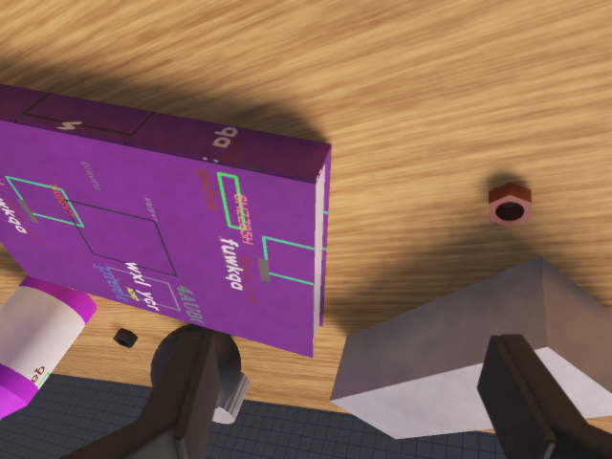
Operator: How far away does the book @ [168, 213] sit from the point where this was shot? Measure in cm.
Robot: Relative to the camera, the book @ [168, 213] sits at a depth of 17.6 cm.
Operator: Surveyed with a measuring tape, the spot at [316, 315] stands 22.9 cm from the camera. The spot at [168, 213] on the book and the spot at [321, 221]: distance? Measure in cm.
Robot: The straight-line distance between the spot at [168, 213] on the book and the spot at [321, 221] is 6.4 cm.
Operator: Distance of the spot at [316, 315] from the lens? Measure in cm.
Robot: The spot at [316, 315] sits 22.9 cm from the camera.
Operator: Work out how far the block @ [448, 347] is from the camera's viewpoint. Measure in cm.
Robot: Along the camera's viewing axis, the block @ [448, 347] is 17.4 cm out.
